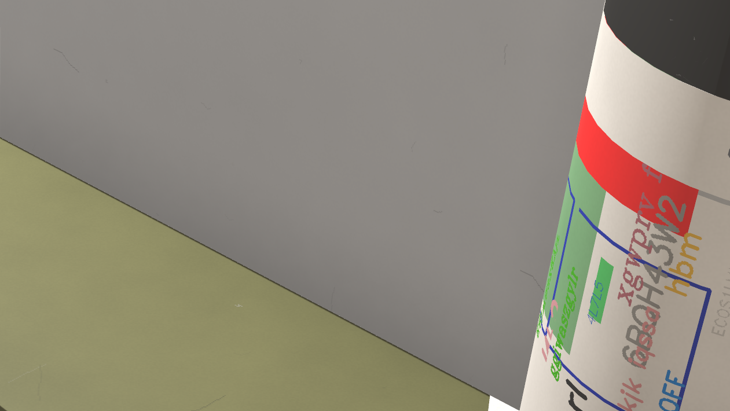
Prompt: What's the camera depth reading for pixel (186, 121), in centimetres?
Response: about 51.9cm

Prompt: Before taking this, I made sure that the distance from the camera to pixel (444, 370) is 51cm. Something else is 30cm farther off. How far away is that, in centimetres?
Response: 81cm

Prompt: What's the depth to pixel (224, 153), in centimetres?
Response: about 54cm

